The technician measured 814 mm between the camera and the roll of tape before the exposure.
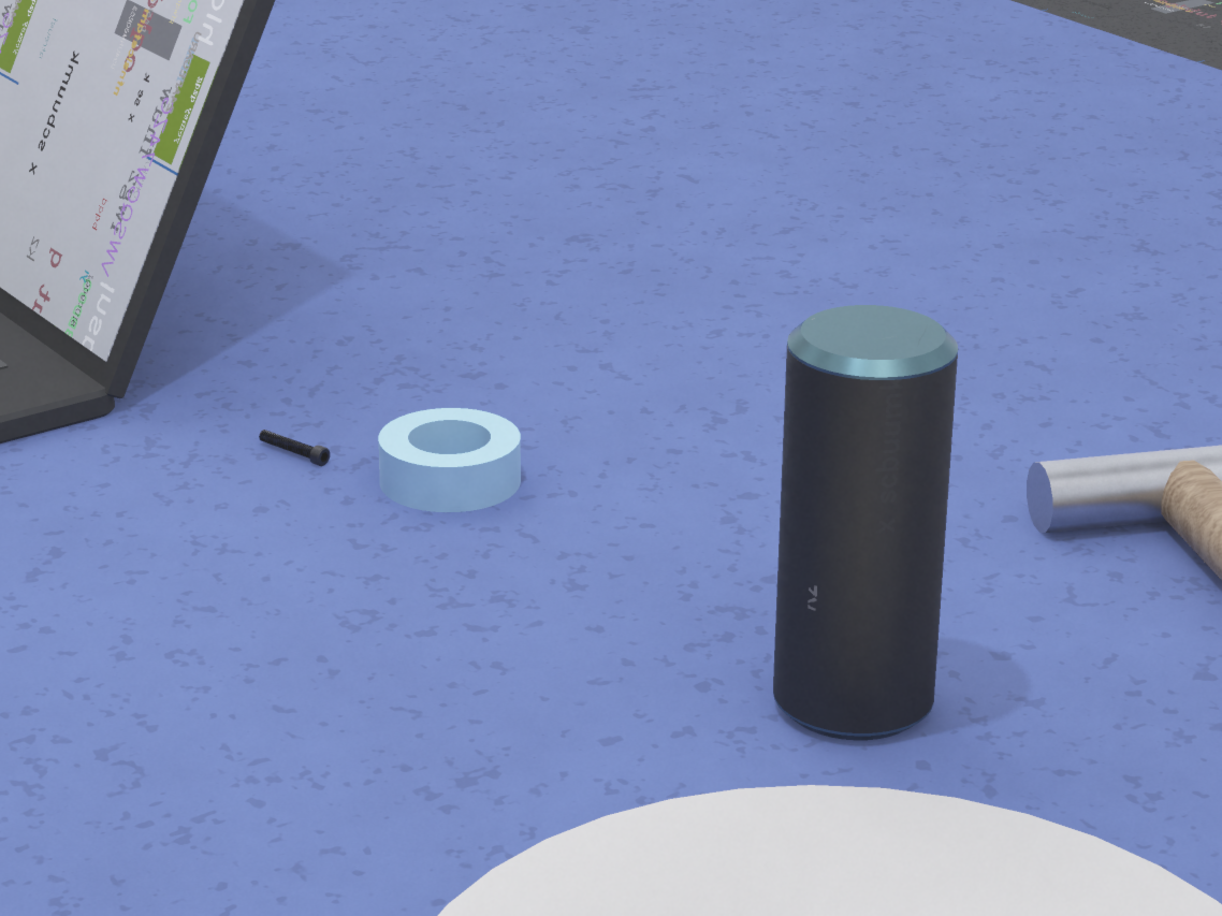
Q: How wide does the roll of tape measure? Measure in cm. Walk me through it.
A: Depth ≈ 81.4 cm (as stated)
Endpoints: (379, 460), (520, 460)
Span in pixels = 520 - 379 = 141 px
Focal length ≈ 2790 px
Real span = depth * span in pixels / focal length = 81.4 * 141 / 2790 = 4.1 cm
